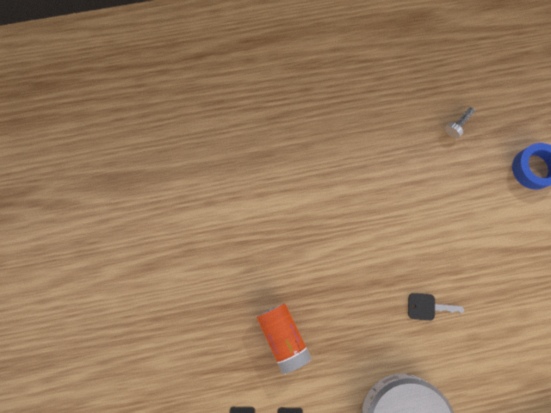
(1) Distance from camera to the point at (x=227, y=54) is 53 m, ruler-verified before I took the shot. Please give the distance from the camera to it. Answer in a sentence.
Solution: 53 m can't be right. It looks like about 53.4cm.
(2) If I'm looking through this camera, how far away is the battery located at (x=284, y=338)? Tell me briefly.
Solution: 43.9cm from the camera.
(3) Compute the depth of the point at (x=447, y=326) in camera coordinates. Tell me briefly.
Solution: Roughly 47.3cm from the viewpoint.
